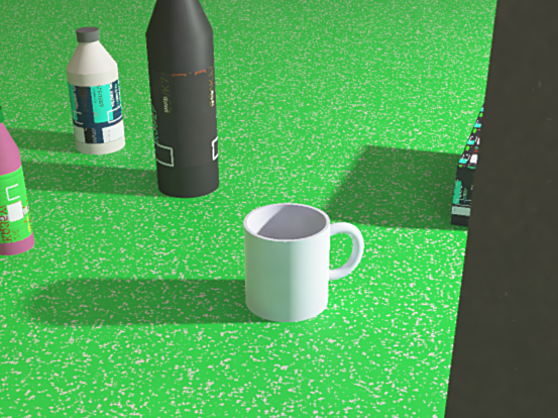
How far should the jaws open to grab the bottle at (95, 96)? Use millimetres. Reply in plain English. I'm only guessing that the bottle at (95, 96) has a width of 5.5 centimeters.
The bottle at (95, 96): about 64 millimetres.
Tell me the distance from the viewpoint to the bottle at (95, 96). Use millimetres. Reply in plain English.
Close to 1143 millimetres.
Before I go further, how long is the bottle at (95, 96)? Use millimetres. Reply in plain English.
161 millimetres.
